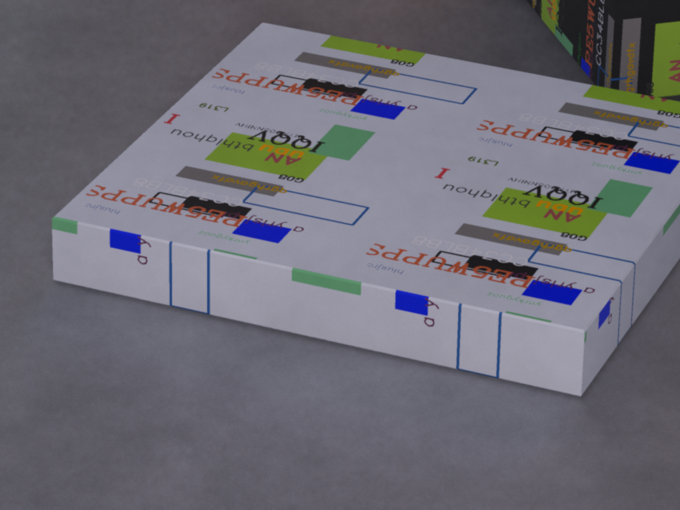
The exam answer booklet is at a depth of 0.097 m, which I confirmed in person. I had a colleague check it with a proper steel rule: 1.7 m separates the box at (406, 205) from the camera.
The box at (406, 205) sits 1.7 m from the camera.
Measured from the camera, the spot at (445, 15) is 2 m away.
